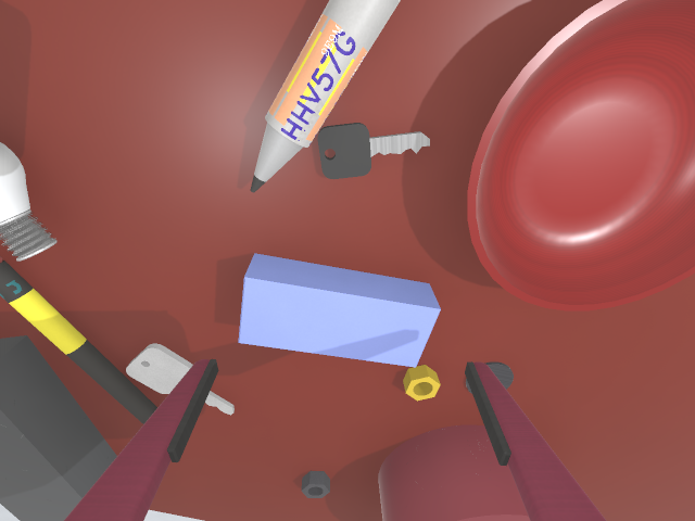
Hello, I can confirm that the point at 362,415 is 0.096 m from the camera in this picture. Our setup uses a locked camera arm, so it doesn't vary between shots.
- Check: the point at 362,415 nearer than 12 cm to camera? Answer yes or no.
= yes
